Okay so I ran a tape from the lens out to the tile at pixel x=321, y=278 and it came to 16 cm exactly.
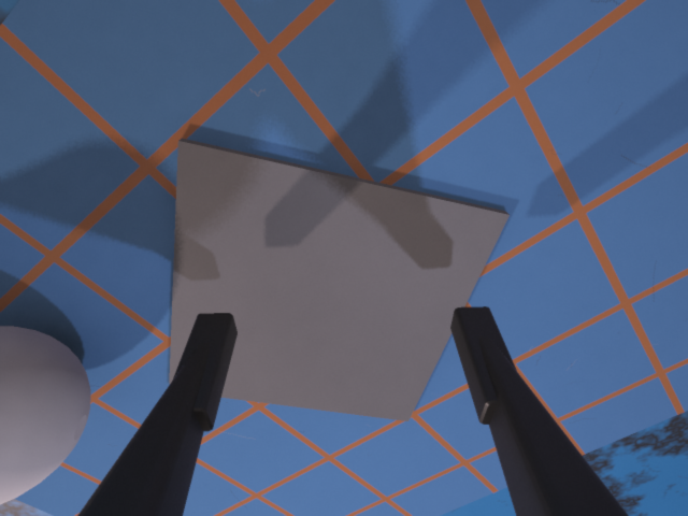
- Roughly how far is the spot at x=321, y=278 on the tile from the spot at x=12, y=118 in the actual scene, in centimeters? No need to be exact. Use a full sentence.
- Between the spot at x=321, y=278 on the tile and the spot at x=12, y=118, the distance is 12 cm.
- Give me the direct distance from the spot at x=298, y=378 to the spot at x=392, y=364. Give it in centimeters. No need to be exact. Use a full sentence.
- A straight line from the spot at x=298, y=378 to the spot at x=392, y=364 would be 5 cm long.
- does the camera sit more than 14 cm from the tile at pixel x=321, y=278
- yep
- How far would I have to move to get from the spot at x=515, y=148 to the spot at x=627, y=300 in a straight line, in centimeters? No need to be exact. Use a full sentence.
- In the real scene, the spot at x=515, y=148 and the spot at x=627, y=300 are separated by 10 cm, point to point.
